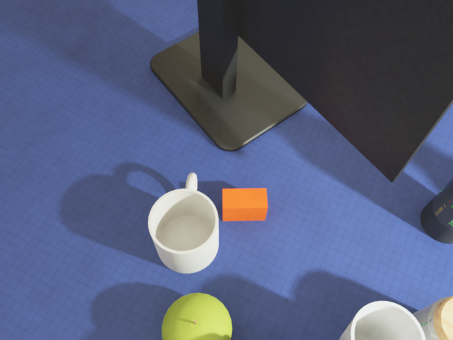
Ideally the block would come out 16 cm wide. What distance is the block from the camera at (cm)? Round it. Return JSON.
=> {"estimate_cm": 56}
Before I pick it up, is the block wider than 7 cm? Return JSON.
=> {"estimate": false}
